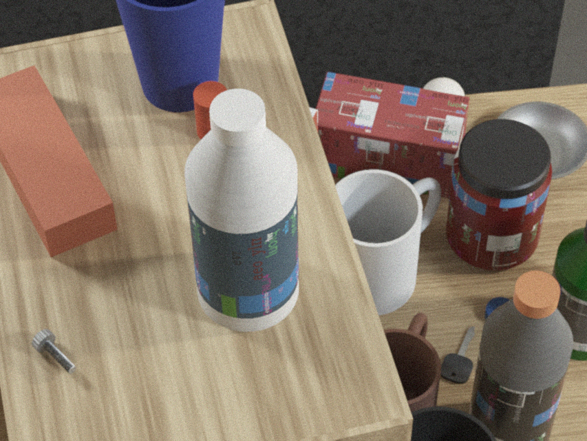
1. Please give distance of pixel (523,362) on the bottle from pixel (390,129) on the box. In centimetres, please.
roughly 30.1 cm
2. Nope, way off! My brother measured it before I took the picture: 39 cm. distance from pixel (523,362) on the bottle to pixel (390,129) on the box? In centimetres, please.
39 cm
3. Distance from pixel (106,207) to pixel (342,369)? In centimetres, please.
roughly 23.7 cm
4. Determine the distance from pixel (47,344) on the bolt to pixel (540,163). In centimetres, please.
roughly 59.4 cm
